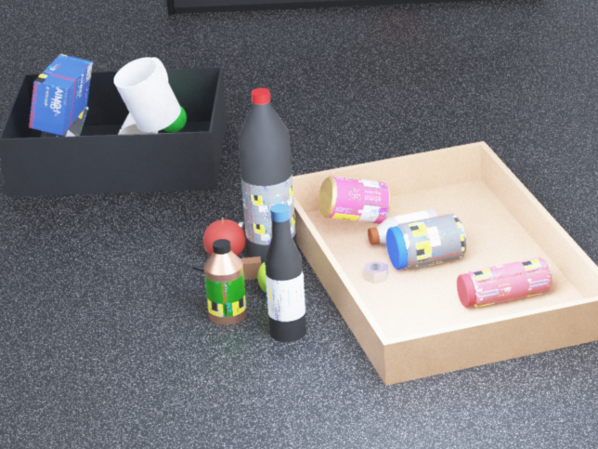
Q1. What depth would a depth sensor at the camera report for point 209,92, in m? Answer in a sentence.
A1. The depth is 3.76 metres.

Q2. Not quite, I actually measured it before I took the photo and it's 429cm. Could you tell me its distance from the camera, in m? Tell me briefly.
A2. 4.29 metres, going by the figure you gave.

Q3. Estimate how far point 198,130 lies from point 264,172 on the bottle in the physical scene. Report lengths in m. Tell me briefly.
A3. Straight line: 0.68 metres.

